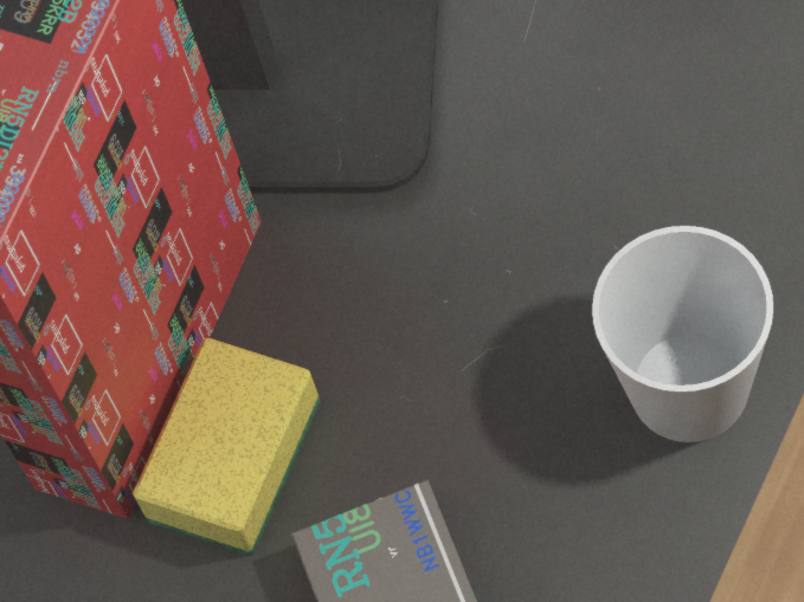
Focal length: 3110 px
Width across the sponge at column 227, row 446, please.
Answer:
0.06m
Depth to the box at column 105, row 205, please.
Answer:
1.35m
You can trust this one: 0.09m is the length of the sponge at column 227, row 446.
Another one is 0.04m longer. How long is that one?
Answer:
0.13m
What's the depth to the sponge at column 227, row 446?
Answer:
1.44m
